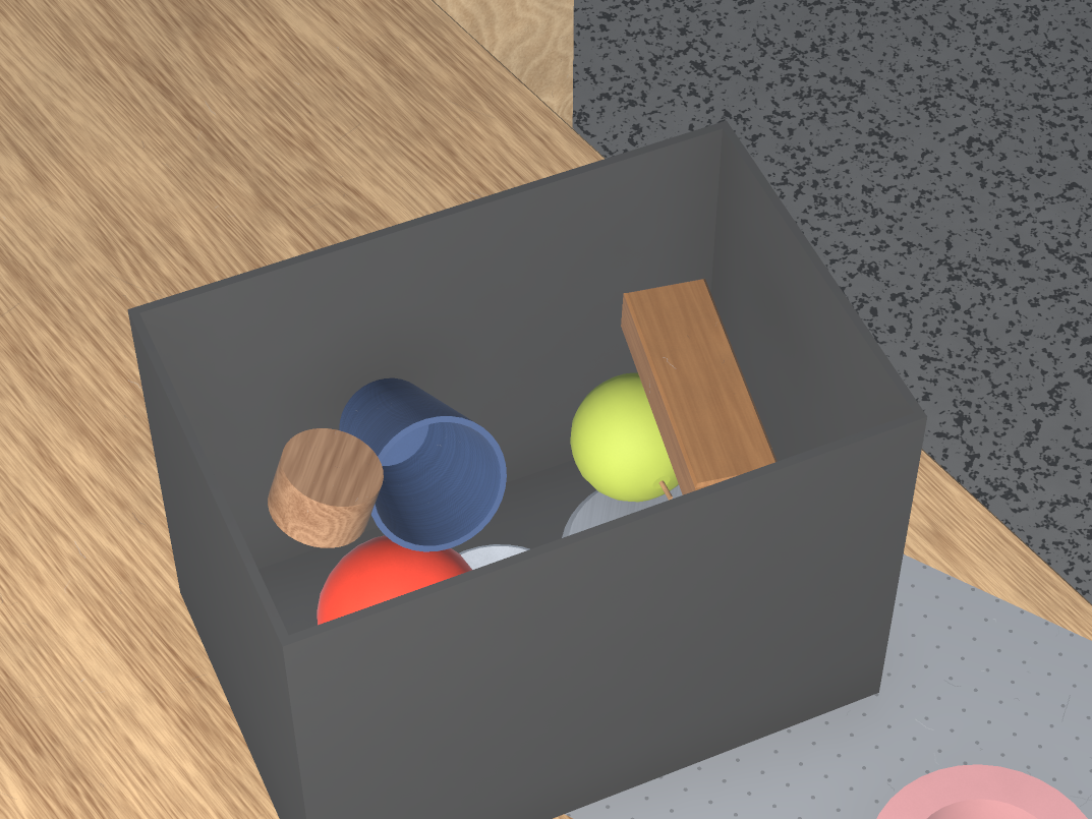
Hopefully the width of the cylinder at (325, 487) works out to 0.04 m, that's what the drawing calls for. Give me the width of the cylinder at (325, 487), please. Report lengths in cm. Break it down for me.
Depth ~ 120.5 cm
Edges: (275, 471), (374, 504)
Apparent span = sqrt((374 - 275)**2 + (504 - 471)**2) = 104 px
Focal length ~ 2690 px
Actual span = depth * apparent span / focal length = 120.5 * 104 / 2690 = 4.7 cm
